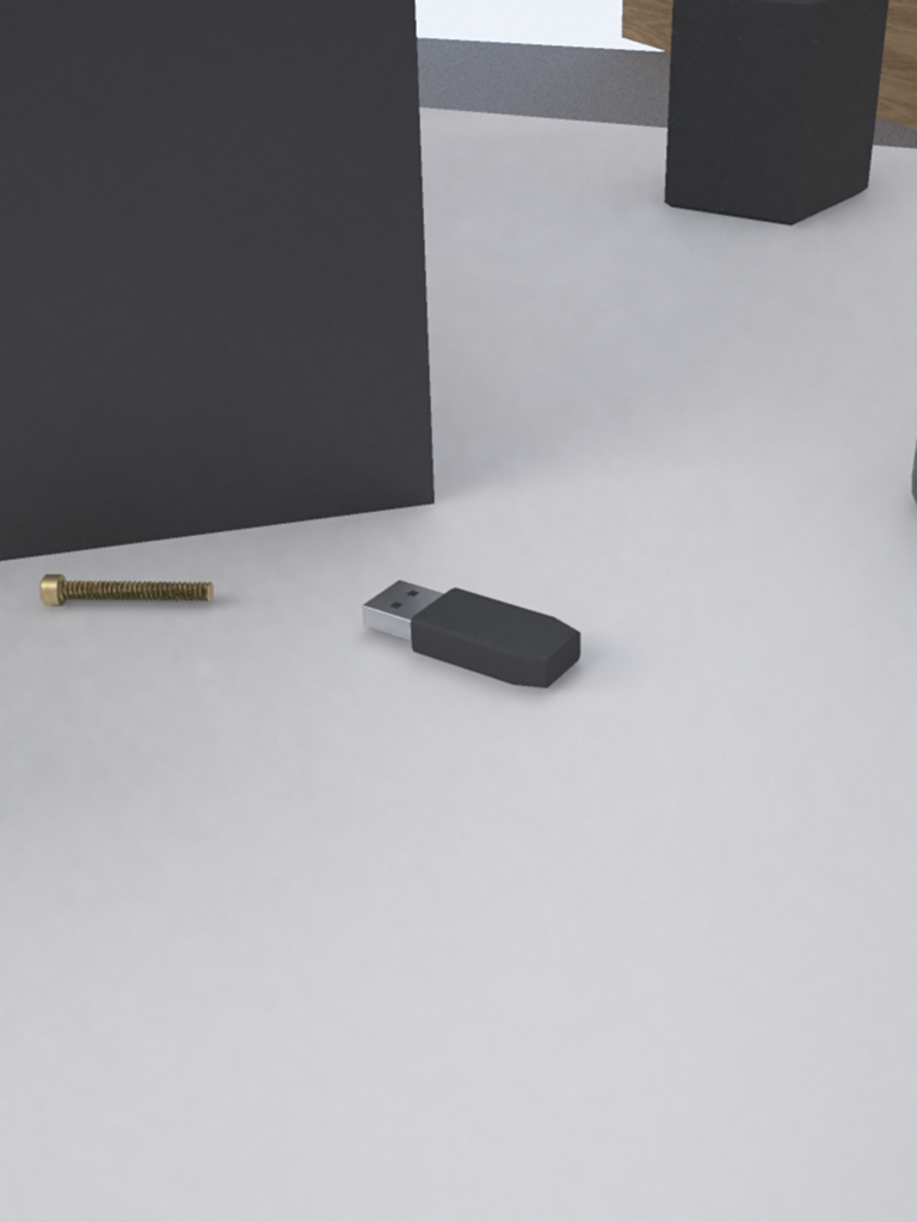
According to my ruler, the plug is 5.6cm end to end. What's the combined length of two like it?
11.2cm

